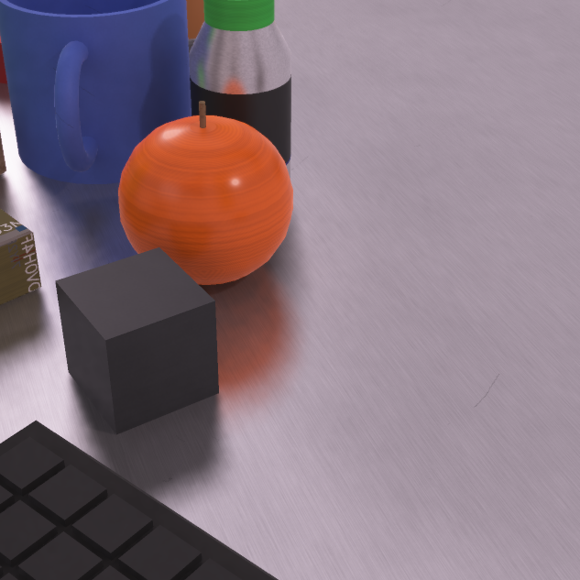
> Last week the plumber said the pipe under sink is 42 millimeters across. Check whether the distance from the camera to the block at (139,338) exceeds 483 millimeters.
no
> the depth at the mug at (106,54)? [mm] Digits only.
460
